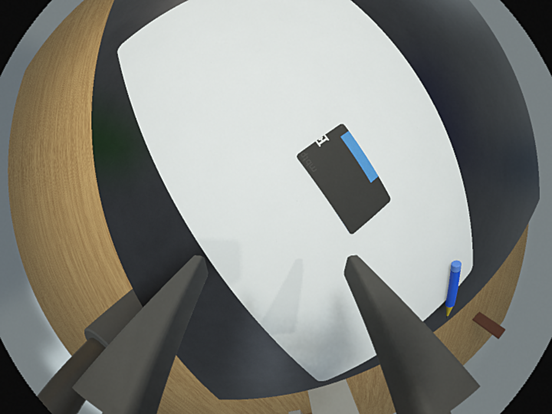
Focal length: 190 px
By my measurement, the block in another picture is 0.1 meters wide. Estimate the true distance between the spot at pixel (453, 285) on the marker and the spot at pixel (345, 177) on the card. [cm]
22.9 centimeters
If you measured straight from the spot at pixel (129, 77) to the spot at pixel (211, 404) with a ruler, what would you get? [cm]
259.7 centimeters
